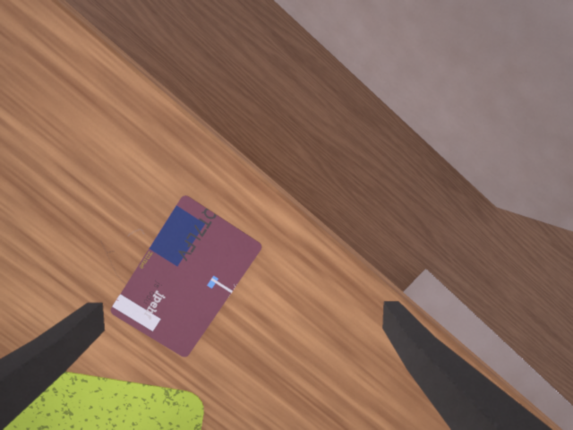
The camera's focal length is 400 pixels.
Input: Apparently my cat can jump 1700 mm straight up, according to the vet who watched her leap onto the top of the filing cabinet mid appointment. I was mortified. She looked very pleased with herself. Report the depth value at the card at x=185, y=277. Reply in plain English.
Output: The depth is 232 mm.
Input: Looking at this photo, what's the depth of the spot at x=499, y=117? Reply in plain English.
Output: 569 mm or so.
